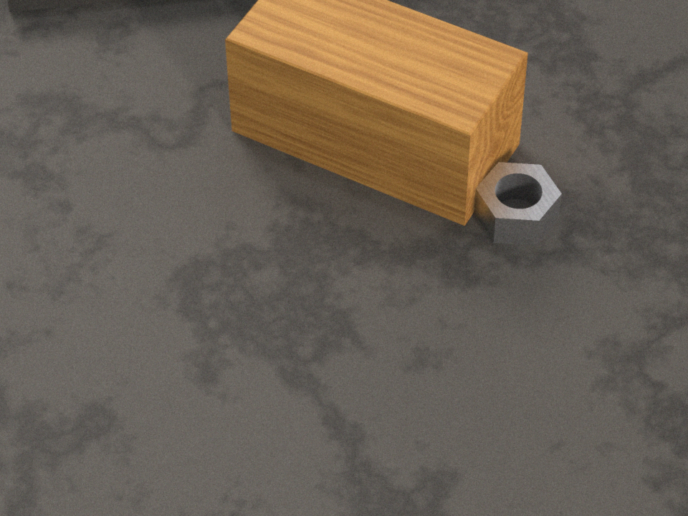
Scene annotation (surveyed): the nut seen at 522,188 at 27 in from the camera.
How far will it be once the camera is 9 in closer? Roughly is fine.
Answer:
It works out to 18 in.
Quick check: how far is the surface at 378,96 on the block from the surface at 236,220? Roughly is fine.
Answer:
I get 3 in.
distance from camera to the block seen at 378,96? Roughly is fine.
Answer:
The depth is 26 in.
